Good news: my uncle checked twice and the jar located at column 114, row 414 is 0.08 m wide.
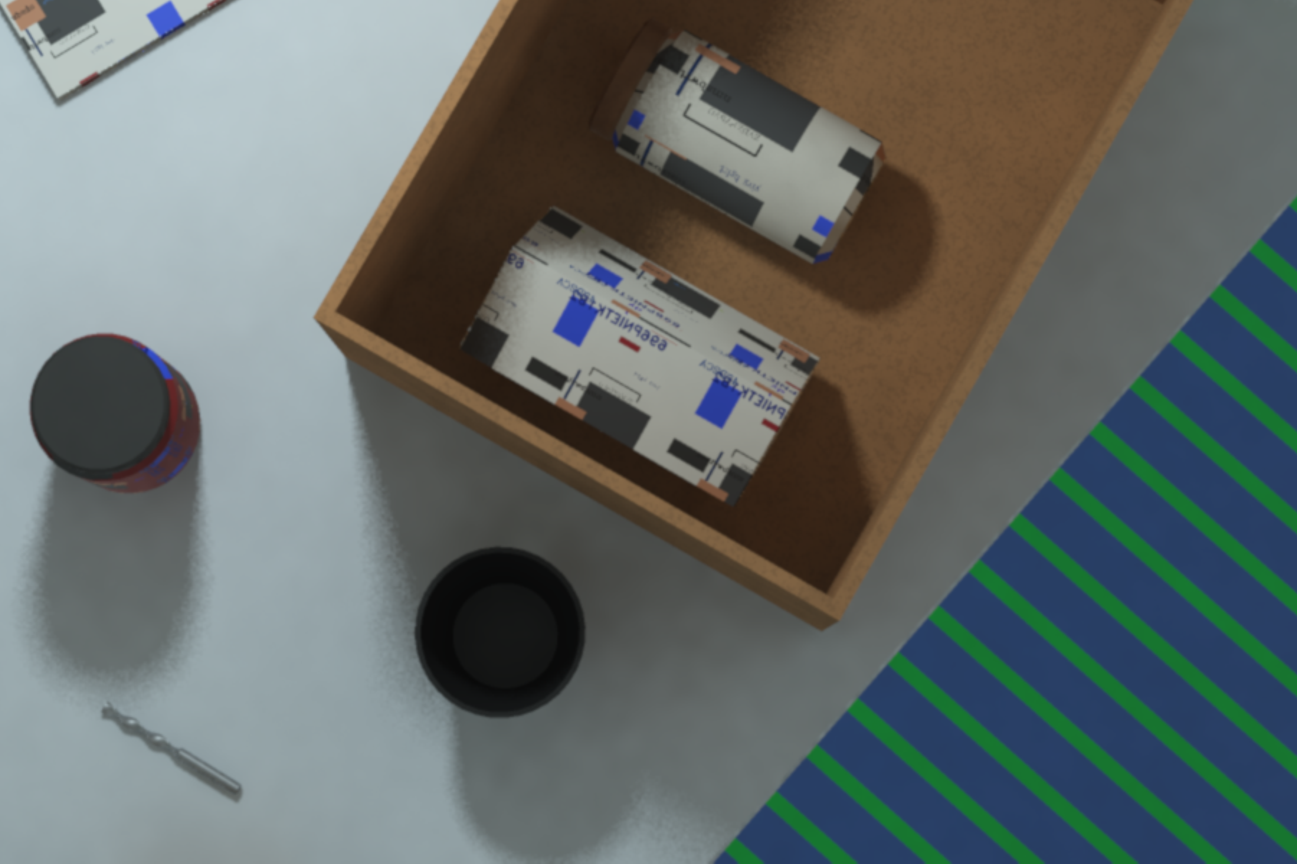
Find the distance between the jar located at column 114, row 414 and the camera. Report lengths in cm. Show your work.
Real size = 8.0 cm (from the question)
Opposite edges: (82, 479), (148, 348)
Size in pixels = sqrt((148 - 82)**2 + (479 - 348)**2) = 147 px
Focal length ~ 4260 px
Depth = focal length * real size / size in pixels = 4260 * 8.0 / 147 = 231.8 cm
